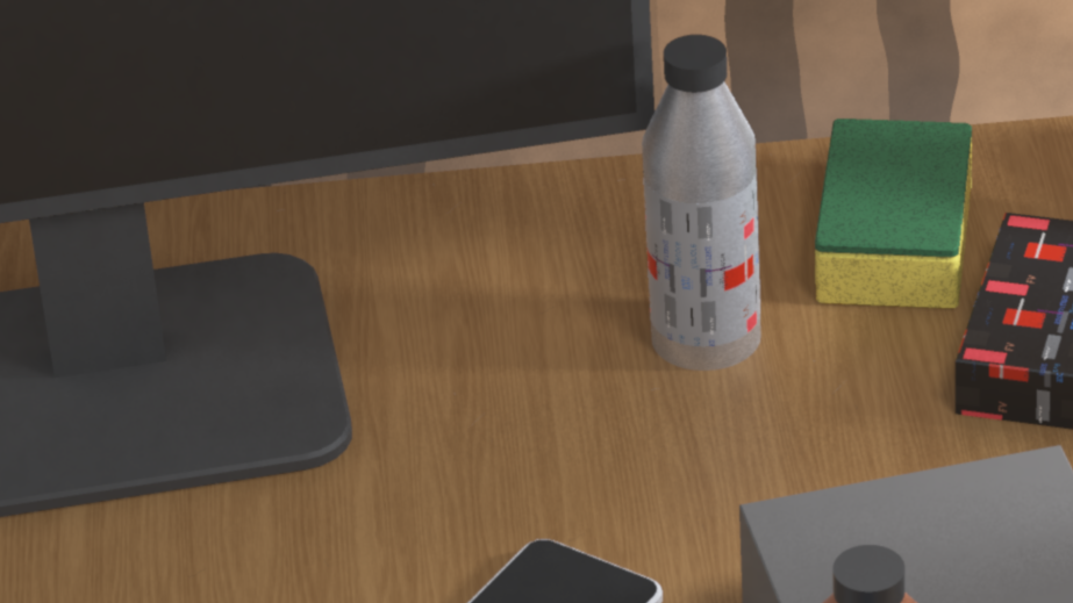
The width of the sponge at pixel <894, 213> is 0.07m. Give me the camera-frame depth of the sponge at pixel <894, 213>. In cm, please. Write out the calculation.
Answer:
Real span ≈ 7.0 cm, as given
Edge pixels: (820, 210), (967, 216)
Apparent span = √((967 − 820)² + (216 − 210)²) = 147 px
Focal length ≈ 4270 px
Depth = focal length × real span / apparent span = 4270 × 7.0 / 147 = 203.3 cm
